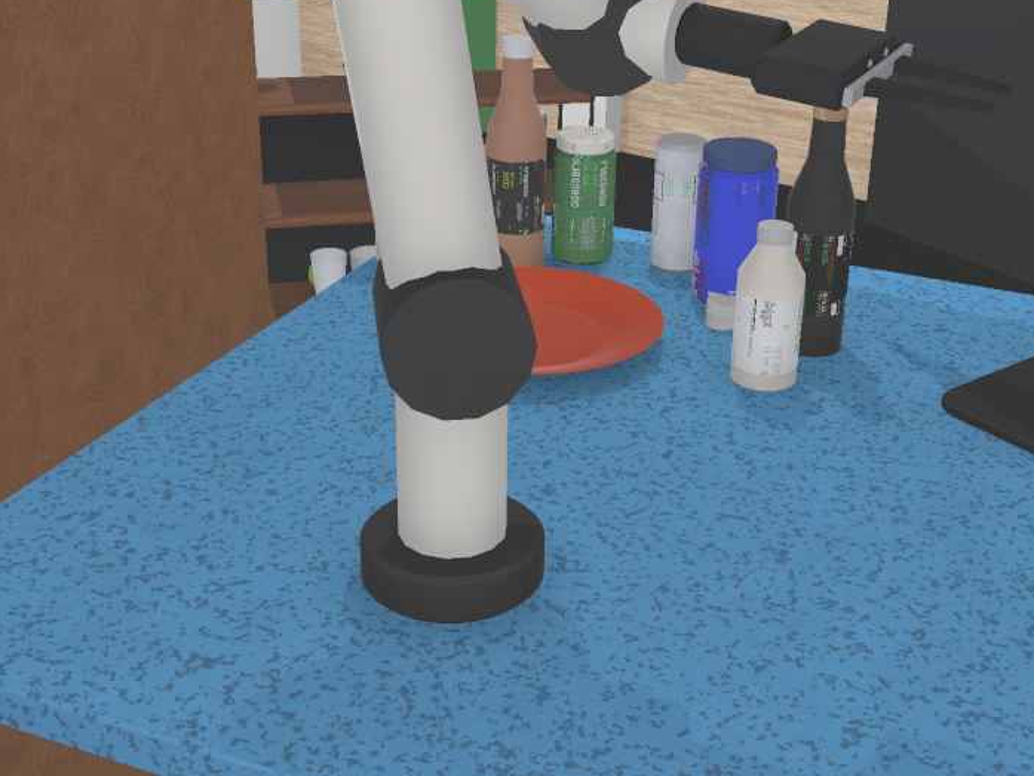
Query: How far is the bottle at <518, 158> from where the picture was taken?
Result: approx. 1.49 meters
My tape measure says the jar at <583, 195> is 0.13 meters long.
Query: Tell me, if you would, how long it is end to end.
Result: 0.13 meters
